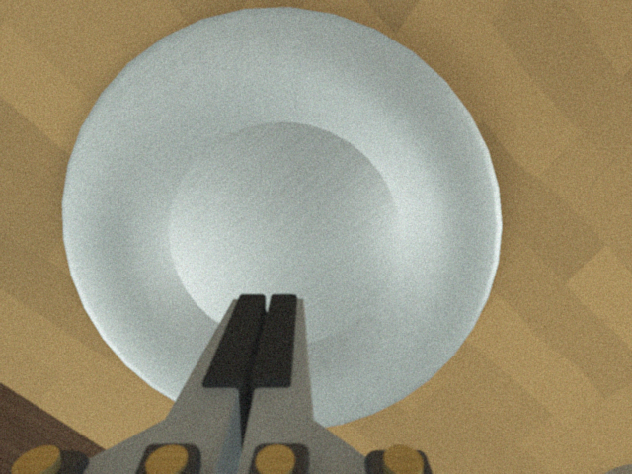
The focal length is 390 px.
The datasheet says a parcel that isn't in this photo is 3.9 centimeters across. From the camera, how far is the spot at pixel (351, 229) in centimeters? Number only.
20.8
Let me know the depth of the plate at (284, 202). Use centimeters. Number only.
20.4
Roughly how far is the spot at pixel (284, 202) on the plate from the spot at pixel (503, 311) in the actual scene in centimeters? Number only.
14.1
